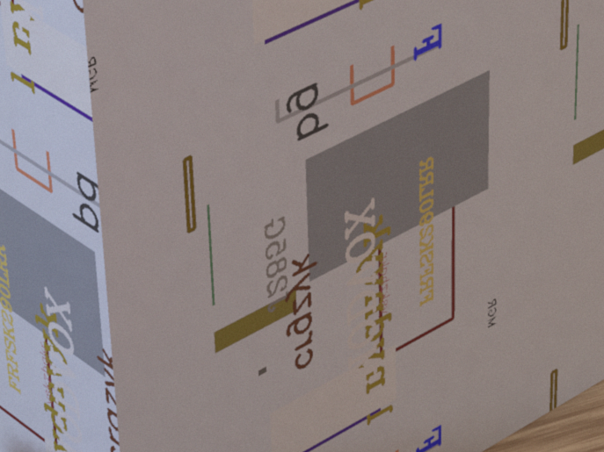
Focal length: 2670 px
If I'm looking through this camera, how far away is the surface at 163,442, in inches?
26
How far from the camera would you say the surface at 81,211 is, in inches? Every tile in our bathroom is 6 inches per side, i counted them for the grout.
25
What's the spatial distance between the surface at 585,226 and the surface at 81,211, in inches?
7
